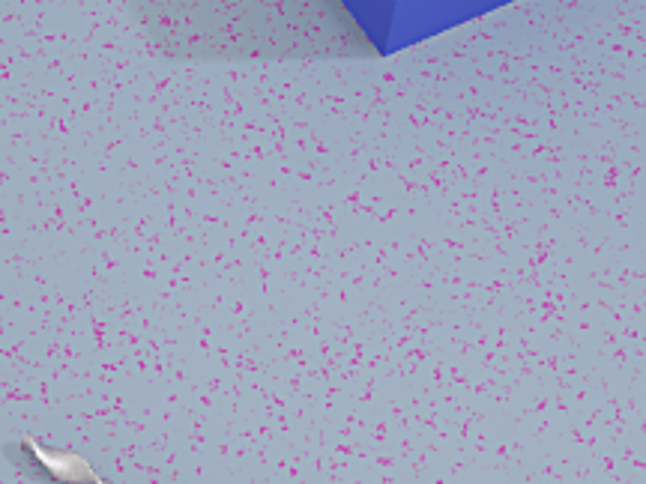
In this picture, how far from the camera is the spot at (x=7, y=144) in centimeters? 21.7 cm
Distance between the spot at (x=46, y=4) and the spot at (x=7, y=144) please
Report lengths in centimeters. 3.5 cm
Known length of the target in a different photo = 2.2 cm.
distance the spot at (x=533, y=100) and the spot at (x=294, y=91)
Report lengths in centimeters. 4.8 cm
